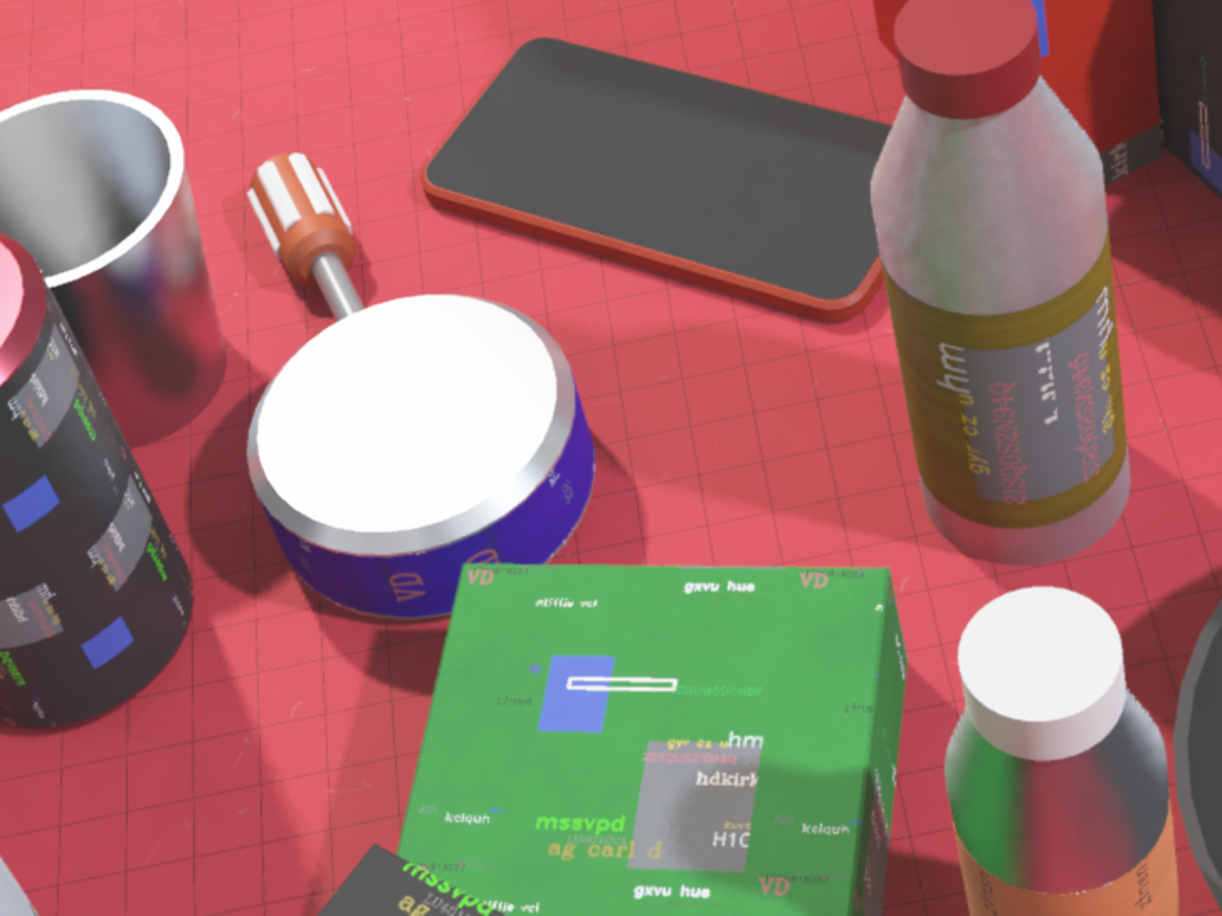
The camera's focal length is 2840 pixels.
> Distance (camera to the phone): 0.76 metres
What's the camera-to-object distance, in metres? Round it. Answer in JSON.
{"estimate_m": 0.76}
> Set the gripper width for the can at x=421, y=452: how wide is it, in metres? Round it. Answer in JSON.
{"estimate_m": 0.08}
